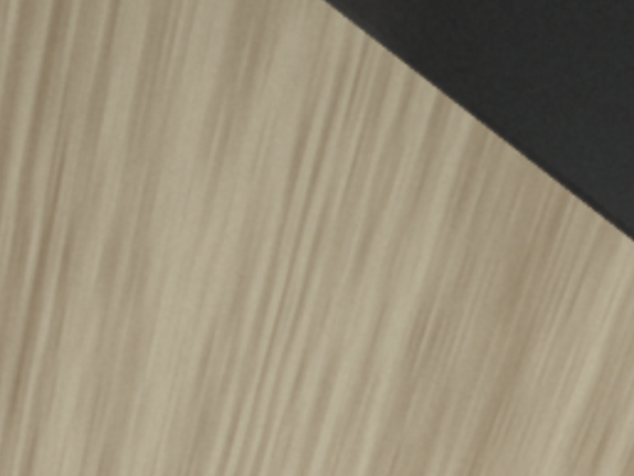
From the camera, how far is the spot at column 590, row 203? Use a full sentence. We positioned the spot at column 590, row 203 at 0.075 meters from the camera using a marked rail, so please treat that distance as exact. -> The spot at column 590, row 203 sits 0.075 meters from the camera.
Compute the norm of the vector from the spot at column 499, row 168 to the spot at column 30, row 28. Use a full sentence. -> The vector from the spot at column 499, row 168 to the spot at column 30, row 28 has a length of 0.076 meters.
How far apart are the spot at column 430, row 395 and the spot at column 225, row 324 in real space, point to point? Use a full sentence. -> The direct distance between the spot at column 430, row 395 and the spot at column 225, row 324 works out to 0.038 meters.
